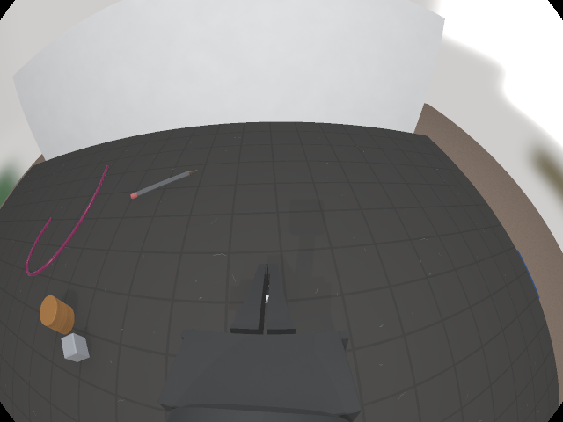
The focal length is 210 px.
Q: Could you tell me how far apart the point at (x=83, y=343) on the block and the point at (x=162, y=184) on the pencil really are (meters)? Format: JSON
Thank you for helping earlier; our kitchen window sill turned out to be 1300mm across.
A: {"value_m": 0.245}
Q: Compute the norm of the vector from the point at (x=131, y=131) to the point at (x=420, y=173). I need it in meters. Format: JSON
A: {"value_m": 0.73}
